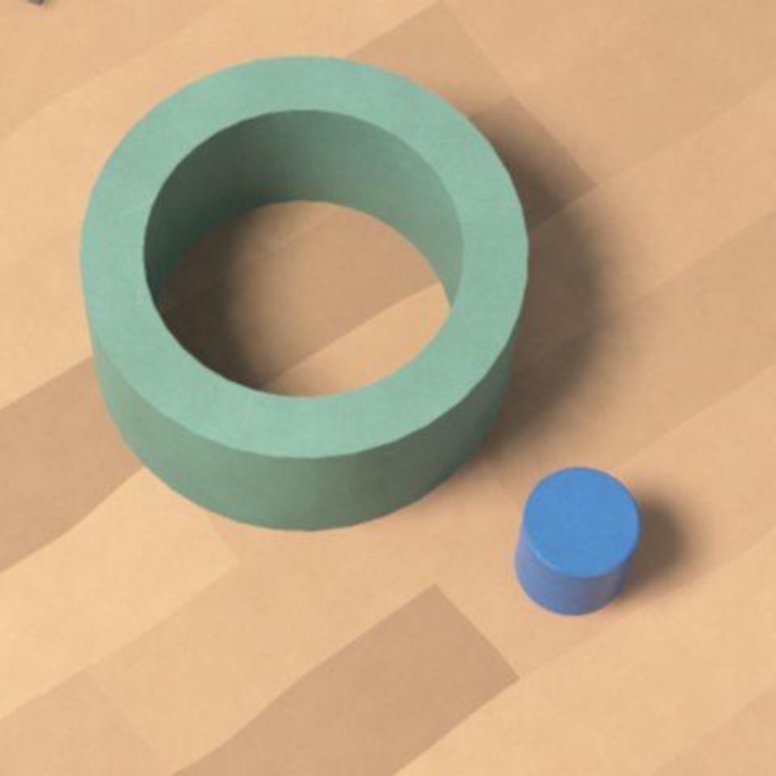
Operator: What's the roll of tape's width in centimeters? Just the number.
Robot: 10.3
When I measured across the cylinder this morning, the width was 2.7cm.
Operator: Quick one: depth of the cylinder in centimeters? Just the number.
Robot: 64.2
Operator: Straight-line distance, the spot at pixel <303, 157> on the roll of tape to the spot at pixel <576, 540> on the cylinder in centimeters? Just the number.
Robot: 12.3
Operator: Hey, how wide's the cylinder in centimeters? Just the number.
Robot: 2.7
